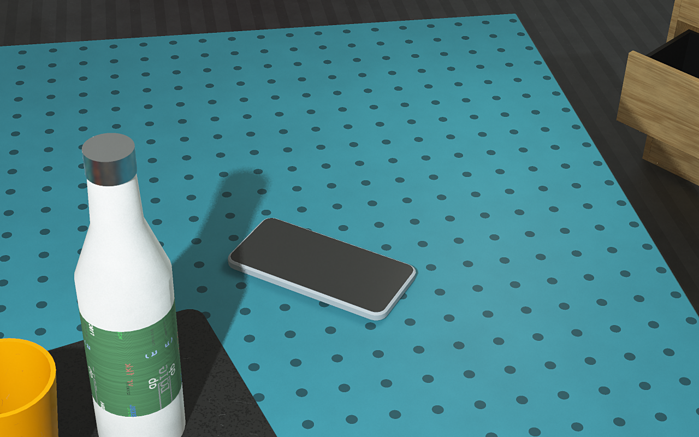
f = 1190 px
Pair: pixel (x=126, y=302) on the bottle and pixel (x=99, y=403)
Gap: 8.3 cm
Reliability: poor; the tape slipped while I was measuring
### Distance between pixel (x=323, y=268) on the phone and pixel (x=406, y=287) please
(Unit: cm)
6.8

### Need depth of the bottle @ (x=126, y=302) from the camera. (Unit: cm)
71.8

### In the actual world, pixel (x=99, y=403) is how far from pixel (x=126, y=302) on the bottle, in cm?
9.9

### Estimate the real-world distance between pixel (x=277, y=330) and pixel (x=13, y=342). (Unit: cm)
22.6

